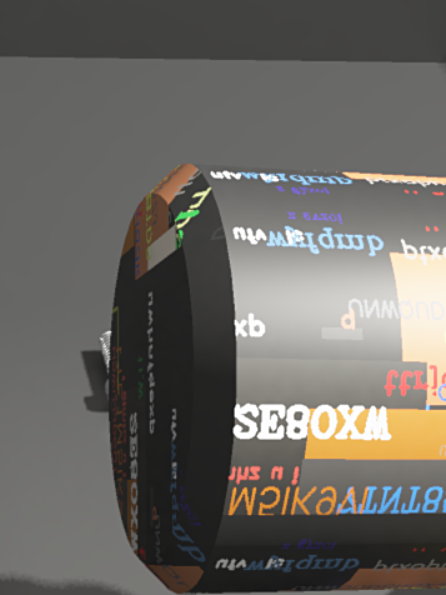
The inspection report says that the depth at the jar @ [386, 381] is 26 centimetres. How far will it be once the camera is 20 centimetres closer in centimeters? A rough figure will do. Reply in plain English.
That comes to 6 centimetres.
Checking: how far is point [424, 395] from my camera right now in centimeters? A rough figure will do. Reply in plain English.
Point [424, 395] is at a depth of 26 centimetres.
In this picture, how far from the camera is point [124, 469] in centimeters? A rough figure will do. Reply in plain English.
The camera is separated from point [124, 469] by 31 centimetres.
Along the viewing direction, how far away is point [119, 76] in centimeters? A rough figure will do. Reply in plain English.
The depth of point [119, 76] is 63 centimetres.
